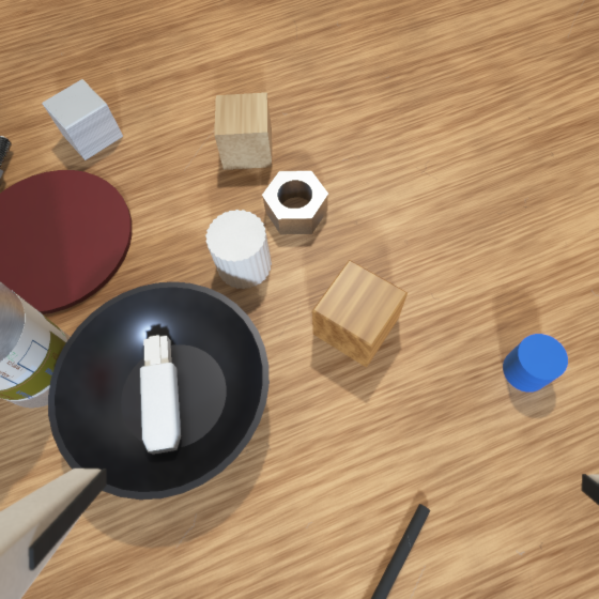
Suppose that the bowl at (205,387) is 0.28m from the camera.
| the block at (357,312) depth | 0.261m |
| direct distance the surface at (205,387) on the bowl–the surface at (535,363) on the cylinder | 0.173m |
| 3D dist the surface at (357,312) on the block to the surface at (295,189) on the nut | 0.108m |
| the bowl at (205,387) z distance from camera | 0.28m |
